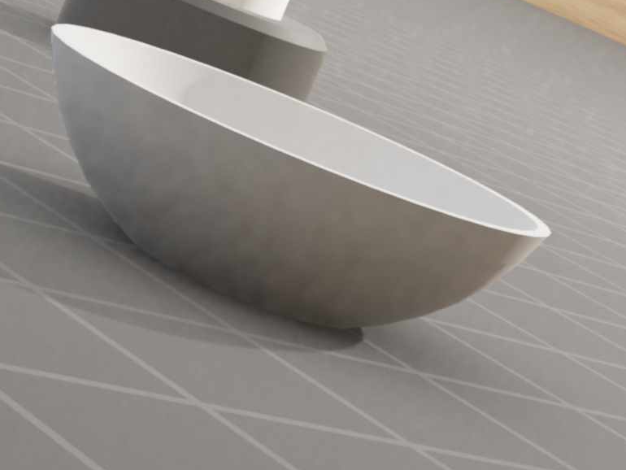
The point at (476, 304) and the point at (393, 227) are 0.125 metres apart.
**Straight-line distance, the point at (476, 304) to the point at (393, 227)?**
0.125 metres

